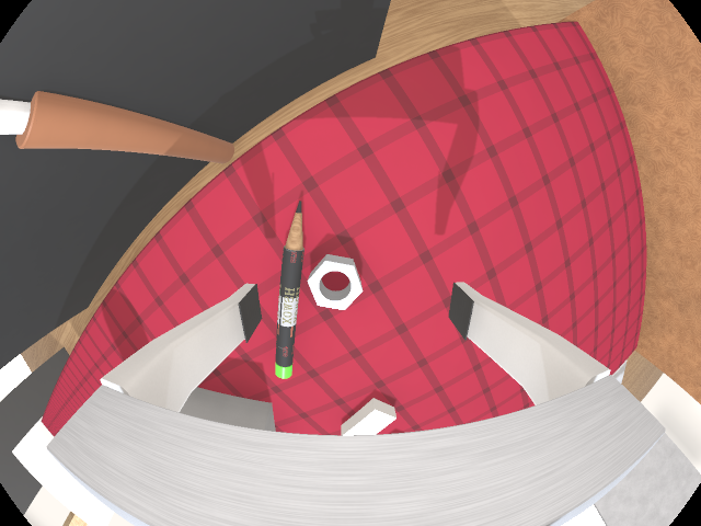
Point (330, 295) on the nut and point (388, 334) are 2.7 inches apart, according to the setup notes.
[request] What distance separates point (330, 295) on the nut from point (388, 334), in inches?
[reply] 2.7 inches
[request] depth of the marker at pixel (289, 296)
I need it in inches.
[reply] Depth: 7.7 inches.
